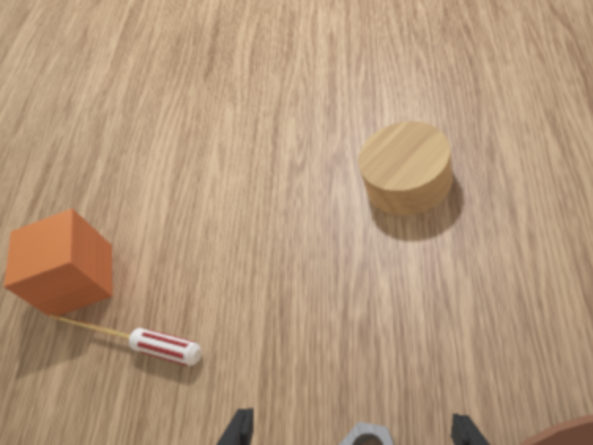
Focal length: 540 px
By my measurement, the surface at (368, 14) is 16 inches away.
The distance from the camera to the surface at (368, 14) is 16 inches.
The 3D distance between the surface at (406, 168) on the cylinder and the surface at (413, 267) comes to 2.1 inches.
